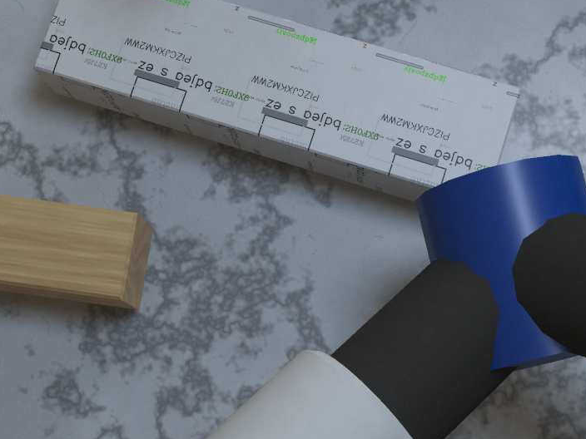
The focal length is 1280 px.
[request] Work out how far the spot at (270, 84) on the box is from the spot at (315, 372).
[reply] Approx. 14.5 cm.
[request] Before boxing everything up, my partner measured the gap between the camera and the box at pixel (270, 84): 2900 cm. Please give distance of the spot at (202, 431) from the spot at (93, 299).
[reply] Approx. 6.8 cm.
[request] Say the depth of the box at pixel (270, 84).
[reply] Roughly 49.5 cm. The 2900 cm figure must have the wrong number or unit.
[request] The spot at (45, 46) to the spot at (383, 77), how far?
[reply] Approx. 13.3 cm.
